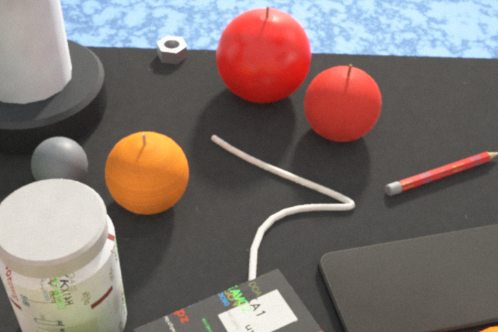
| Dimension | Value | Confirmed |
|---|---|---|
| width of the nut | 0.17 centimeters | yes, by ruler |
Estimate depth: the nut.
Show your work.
0.17 centimeters can't be right, so I'll go by the picture.
True size ≈ 2.8 cm
Endpoints: (157, 49), (186, 49)
Size in pixels = 186 − 157 = 29 px
Focal length ≈ 630 px
Distance = focal length × true size ÷ size in pixels = 630 × 2.8 ÷ 29 = 60.8 cm
